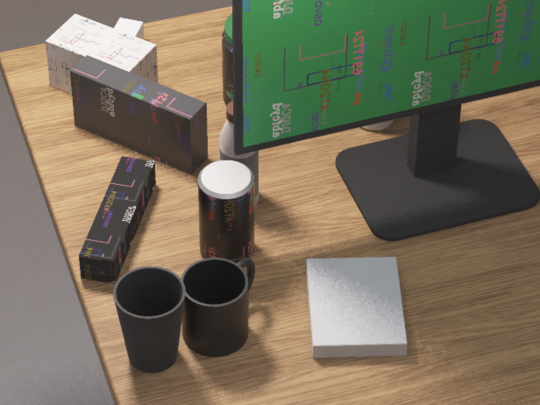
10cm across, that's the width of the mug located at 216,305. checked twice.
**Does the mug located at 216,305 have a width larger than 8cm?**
yes

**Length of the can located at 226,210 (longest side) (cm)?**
16cm

